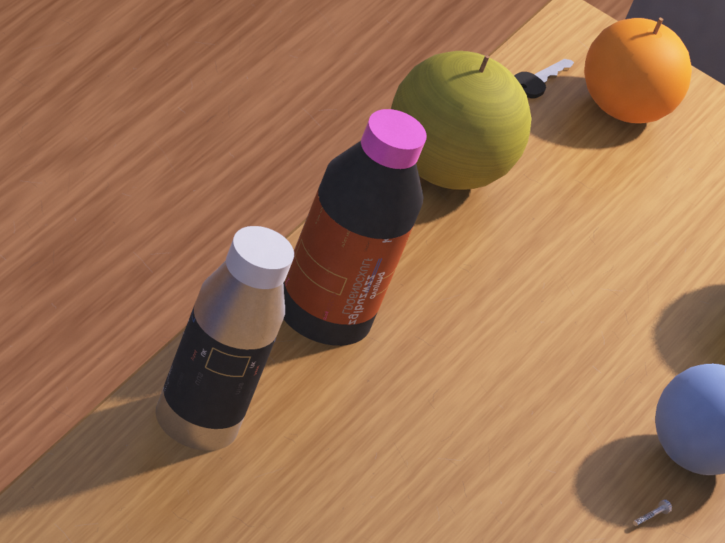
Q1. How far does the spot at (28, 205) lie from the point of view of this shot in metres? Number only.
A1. 3.24

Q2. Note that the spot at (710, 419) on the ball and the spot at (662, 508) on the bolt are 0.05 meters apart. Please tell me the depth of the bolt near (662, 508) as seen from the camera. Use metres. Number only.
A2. 1.98

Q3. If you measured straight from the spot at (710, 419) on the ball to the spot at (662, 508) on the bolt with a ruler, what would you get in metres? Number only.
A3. 0.05

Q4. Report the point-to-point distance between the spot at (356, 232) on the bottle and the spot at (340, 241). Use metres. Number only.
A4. 0.01

